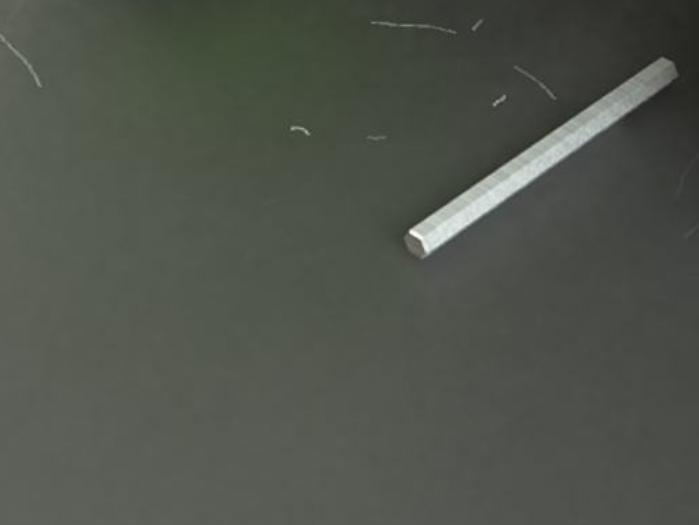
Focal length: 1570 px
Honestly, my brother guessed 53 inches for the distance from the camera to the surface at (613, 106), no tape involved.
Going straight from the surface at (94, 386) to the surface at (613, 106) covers 4 inches.
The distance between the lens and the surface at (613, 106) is 10.5 inches.
